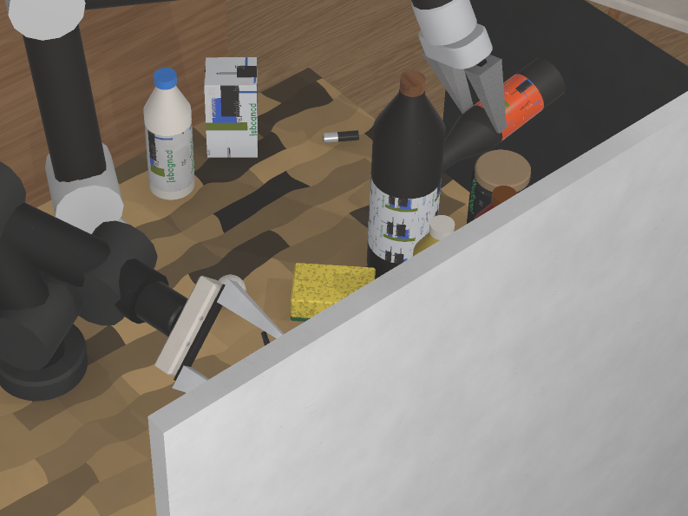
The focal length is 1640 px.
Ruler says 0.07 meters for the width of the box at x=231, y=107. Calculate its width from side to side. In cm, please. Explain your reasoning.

Actual size ≈ 7.0 cm (given)
Answer: 7.0 cm
